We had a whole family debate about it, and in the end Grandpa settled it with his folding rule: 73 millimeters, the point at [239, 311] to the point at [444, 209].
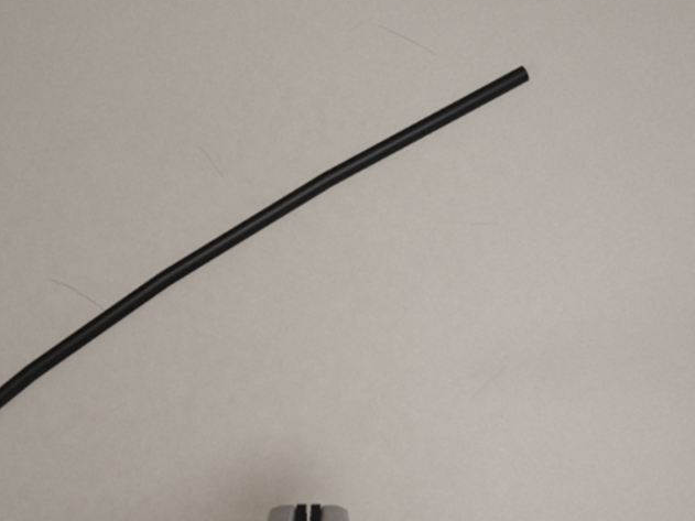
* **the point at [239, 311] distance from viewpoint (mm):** 222
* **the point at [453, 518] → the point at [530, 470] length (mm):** 27
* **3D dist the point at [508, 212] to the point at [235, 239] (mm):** 87
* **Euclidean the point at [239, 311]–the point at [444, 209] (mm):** 73
